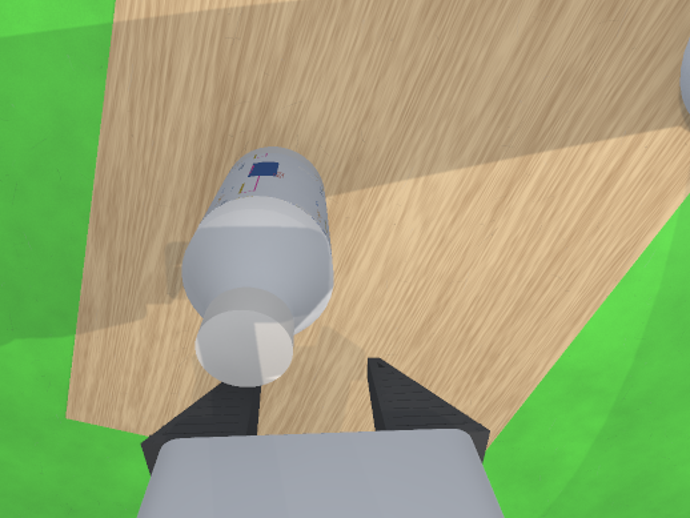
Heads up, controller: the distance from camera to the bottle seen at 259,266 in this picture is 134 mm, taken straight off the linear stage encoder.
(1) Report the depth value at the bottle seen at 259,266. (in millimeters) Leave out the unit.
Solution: 134
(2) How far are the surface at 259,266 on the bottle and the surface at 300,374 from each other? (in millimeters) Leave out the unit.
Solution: 182
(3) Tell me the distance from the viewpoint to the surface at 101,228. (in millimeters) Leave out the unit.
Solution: 239
